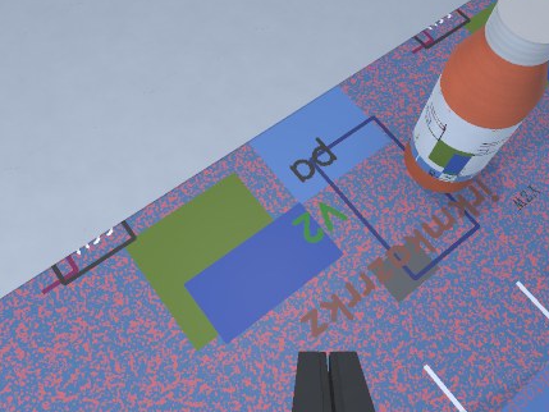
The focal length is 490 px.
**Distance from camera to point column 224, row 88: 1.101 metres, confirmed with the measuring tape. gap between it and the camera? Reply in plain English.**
It's 1.101 metres.

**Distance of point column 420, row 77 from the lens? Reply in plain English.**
0.303 metres.

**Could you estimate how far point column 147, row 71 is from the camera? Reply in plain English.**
The depth is 1.118 metres.

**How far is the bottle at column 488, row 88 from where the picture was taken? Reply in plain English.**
The depth is 0.195 metres.

